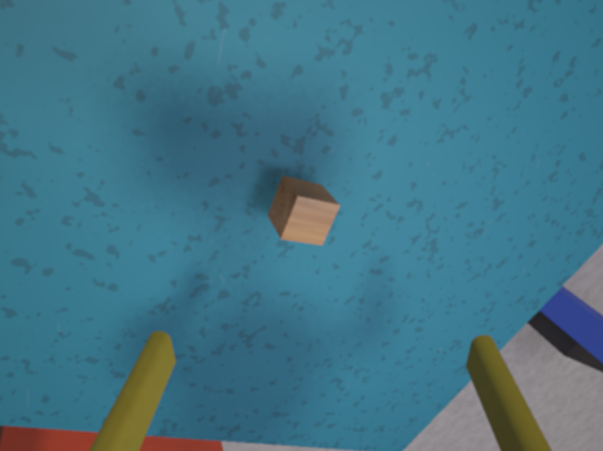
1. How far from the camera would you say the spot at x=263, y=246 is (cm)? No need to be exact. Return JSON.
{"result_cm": 24}
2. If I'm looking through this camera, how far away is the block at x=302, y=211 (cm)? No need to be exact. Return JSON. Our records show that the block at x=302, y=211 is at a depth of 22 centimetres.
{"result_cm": 22}
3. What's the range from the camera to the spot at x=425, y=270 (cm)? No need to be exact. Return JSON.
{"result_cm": 32}
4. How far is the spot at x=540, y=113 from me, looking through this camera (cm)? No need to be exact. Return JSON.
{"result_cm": 28}
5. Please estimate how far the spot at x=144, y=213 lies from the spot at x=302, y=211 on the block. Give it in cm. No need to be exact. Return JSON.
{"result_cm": 8}
